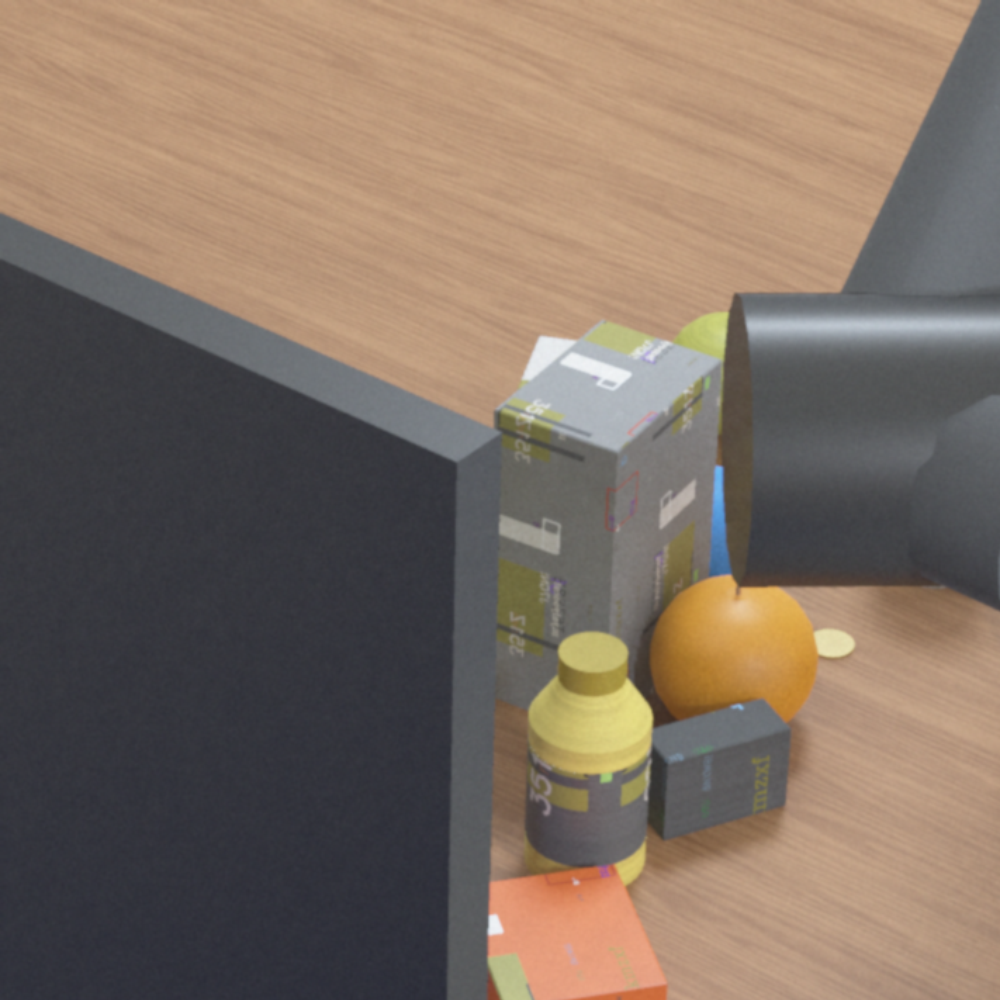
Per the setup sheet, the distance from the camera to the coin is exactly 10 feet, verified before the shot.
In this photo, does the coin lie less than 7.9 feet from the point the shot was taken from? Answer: No
